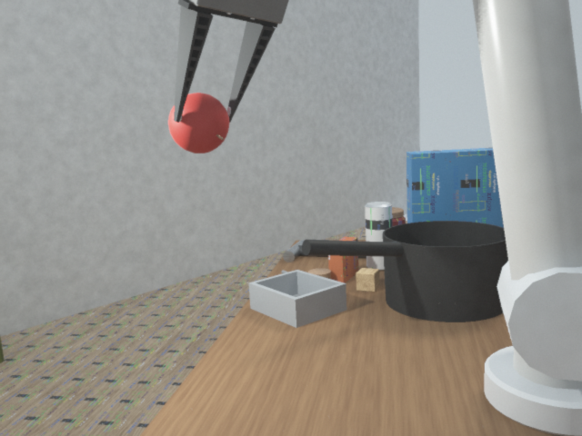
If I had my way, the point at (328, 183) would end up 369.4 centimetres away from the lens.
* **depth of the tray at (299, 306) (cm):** 79.9
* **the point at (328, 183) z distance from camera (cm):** 485.5
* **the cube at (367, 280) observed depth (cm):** 94.5
